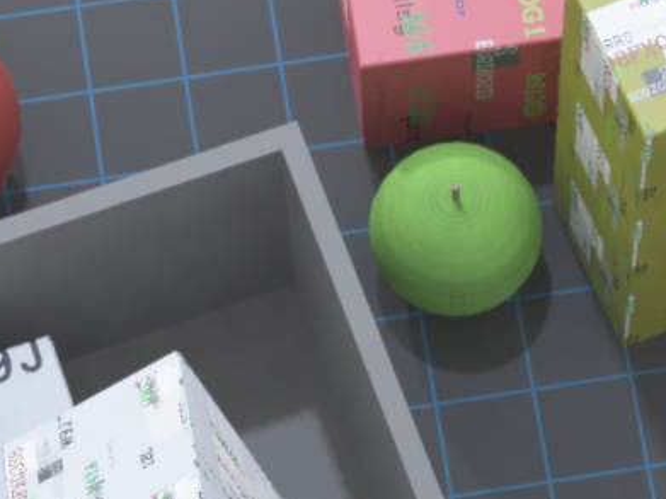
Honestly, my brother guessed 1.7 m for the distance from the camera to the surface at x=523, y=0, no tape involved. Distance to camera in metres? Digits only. 1.41
